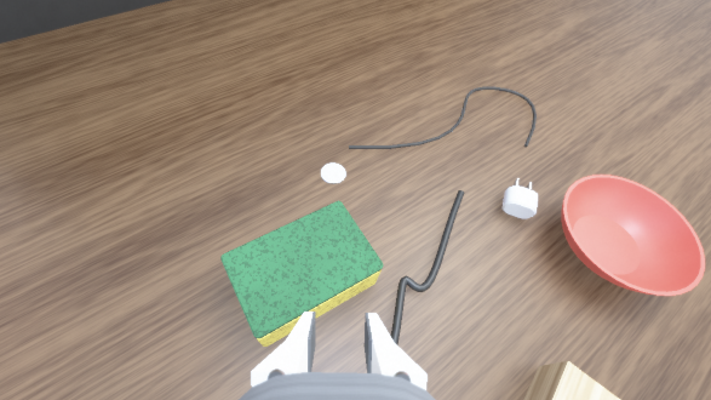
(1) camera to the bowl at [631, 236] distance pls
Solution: Around 327mm.
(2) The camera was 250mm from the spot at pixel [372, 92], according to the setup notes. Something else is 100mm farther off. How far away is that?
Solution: It works out to 350mm.
